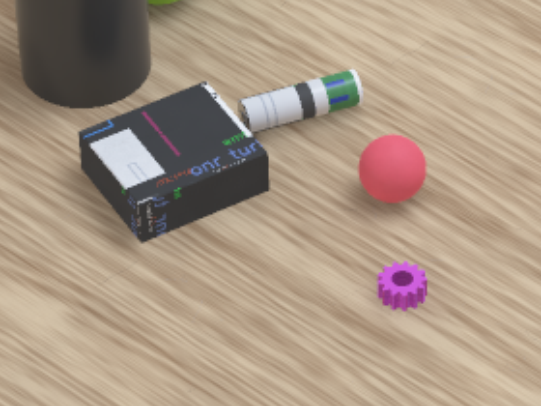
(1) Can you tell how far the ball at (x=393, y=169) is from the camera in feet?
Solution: 7.1 feet
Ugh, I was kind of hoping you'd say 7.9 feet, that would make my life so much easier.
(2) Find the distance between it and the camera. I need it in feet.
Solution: 7.1 feet
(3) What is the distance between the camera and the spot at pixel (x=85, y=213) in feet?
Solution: 7.2 feet
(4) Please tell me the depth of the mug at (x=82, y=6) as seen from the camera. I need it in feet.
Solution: 7.3 feet
